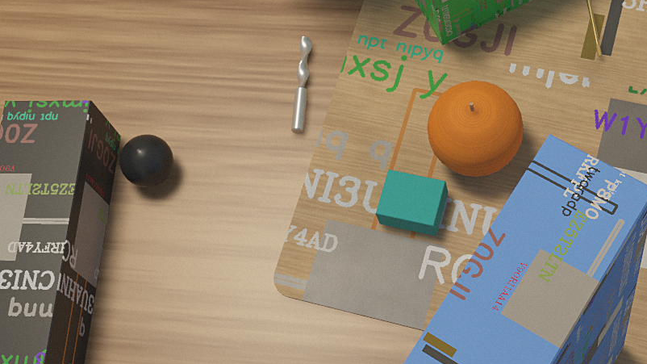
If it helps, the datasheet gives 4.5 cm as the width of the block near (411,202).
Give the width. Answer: 4.5 cm.
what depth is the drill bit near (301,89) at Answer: 88.8 cm.
